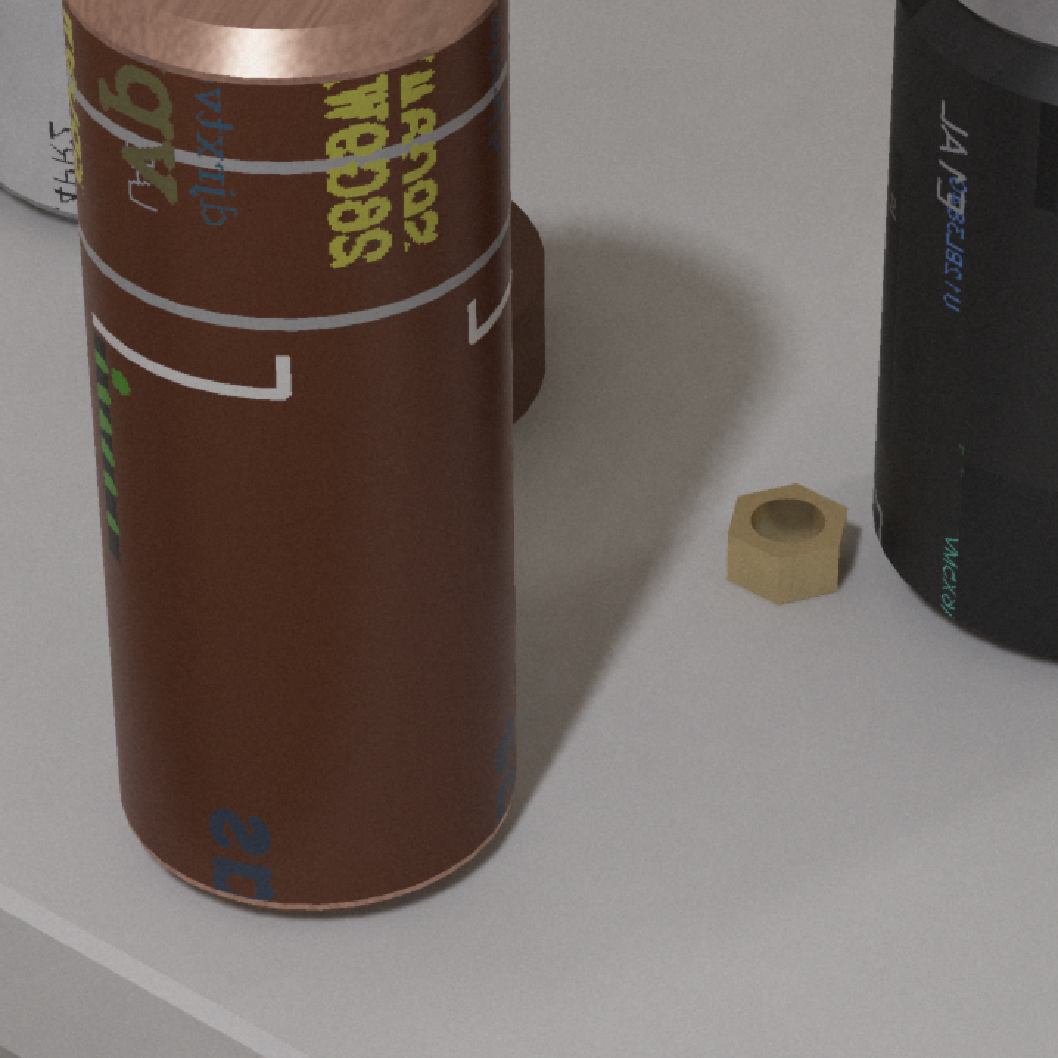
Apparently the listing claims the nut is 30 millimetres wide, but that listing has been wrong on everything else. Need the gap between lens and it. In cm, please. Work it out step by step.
Physical size ≈ 1.7 cm
Edge pixels: (728, 541), (844, 547)
Apparent size = √((844 − 728)² + (547 − 541)²) = 116 px
Focal length ≈ 4790 px
Distance = focal length × physical size ÷ apparent size = 4790 × 1.7 ÷ 116 = 70.2 cm
